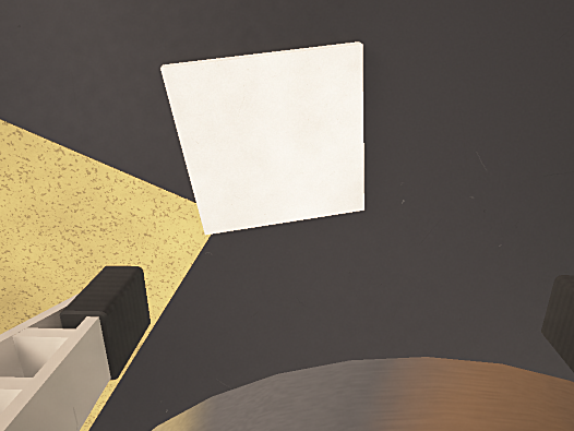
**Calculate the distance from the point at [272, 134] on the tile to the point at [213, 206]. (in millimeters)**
Around 58 mm

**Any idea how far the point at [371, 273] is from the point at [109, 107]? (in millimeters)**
Around 206 mm

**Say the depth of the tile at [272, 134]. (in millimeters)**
Around 225 mm

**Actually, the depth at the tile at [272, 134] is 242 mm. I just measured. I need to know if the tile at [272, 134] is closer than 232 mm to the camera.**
No

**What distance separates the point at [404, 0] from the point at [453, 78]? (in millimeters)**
Around 58 mm

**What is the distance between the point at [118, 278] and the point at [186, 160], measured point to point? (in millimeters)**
Around 150 mm

